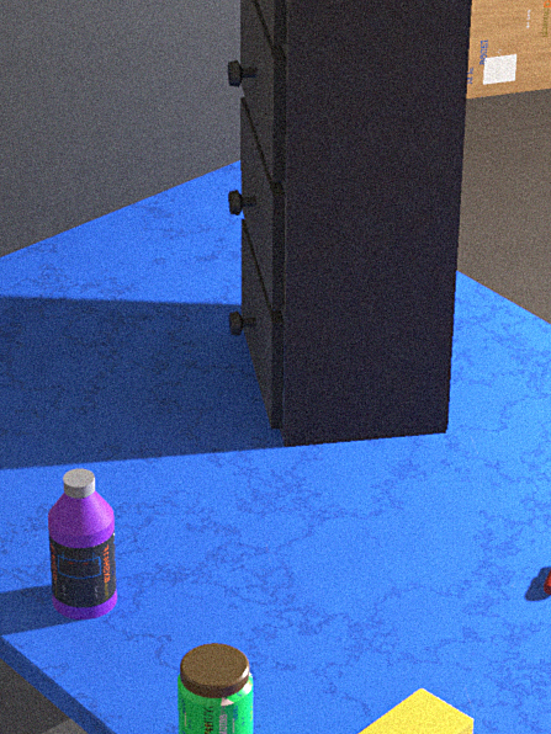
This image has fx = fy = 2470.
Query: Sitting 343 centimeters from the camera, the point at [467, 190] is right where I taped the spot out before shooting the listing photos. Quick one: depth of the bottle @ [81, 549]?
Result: 173 centimeters
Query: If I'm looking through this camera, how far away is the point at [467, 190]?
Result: 343 centimeters
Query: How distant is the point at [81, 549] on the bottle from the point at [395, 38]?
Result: 42 centimeters
